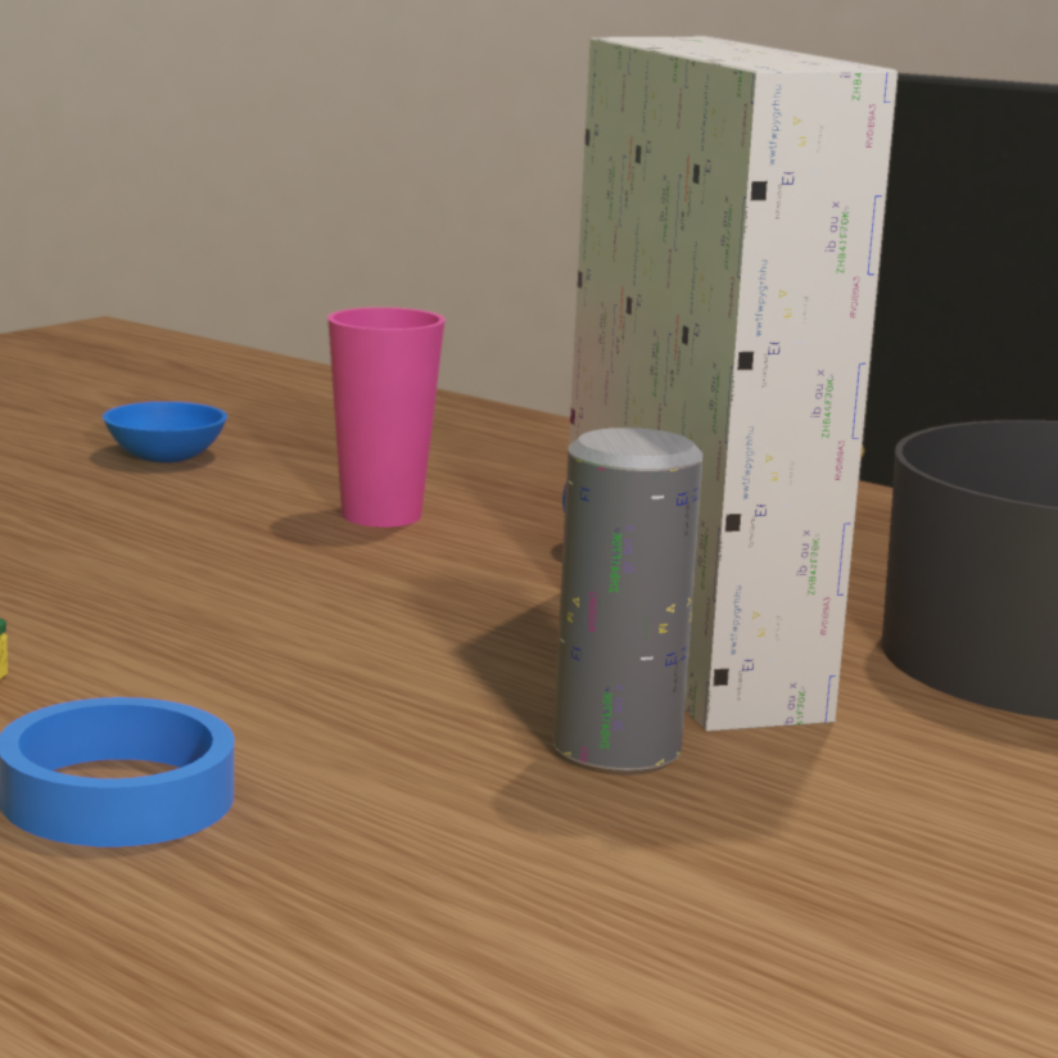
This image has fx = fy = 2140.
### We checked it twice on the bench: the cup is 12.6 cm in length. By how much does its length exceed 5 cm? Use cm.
7.6 cm

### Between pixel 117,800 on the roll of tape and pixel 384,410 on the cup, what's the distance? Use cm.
43.6 cm

